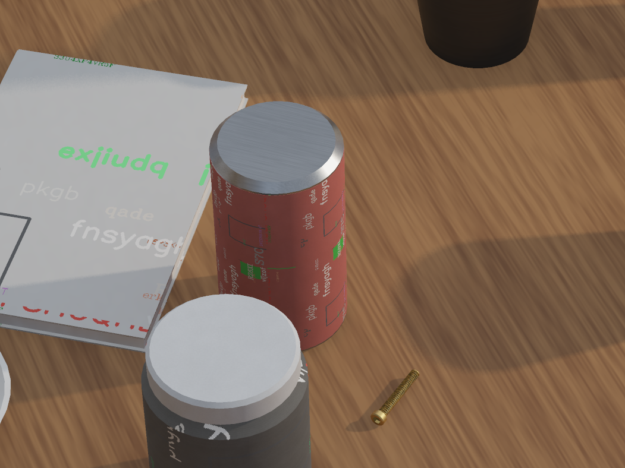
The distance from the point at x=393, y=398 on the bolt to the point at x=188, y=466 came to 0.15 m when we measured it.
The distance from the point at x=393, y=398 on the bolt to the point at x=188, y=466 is 0.15 m.
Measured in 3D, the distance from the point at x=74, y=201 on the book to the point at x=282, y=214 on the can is 0.18 m.
